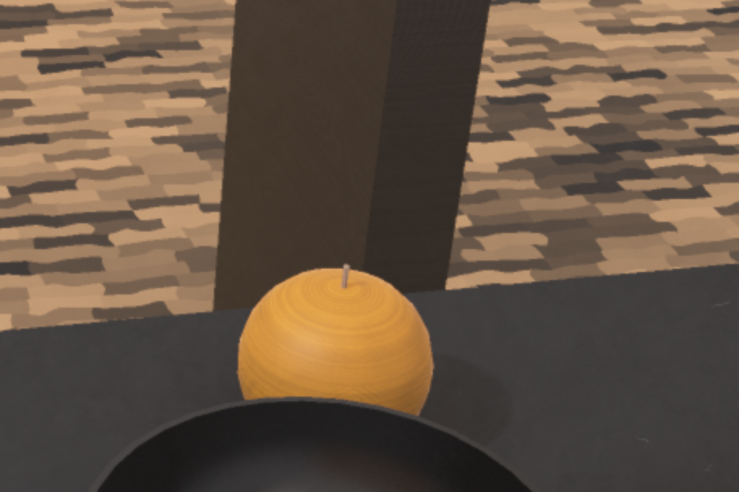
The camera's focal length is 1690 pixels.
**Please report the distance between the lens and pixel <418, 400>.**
about 70.9cm

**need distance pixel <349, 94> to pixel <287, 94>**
about 19cm

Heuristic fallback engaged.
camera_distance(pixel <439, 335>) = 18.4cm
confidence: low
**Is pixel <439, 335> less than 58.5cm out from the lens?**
no

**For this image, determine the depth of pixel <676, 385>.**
about 80.9cm

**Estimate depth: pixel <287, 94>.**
about 174.4cm

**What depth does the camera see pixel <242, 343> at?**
about 71.4cm

